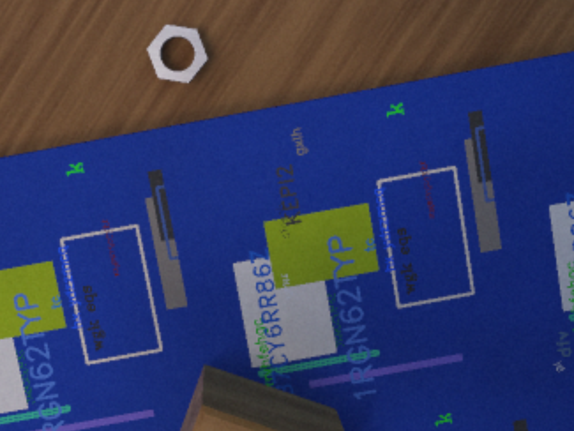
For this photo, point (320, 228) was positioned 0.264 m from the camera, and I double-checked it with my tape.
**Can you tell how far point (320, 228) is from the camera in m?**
0.264 m

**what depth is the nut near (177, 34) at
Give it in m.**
around 0.279 m

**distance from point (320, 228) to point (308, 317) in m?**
around 0.025 m

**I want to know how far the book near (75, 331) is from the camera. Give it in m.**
around 0.262 m

